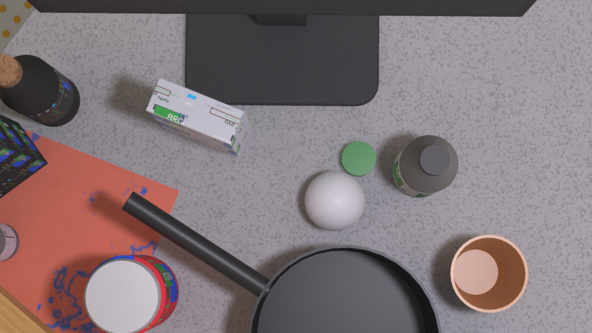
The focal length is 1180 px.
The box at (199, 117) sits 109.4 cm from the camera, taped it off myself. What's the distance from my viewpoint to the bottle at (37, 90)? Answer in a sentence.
It's 109.9 cm away.
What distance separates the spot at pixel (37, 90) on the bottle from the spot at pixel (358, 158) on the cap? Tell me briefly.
Straight line: 33.8 cm.
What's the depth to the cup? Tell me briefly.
Depth: 123 cm.
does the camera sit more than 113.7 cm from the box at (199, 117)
No
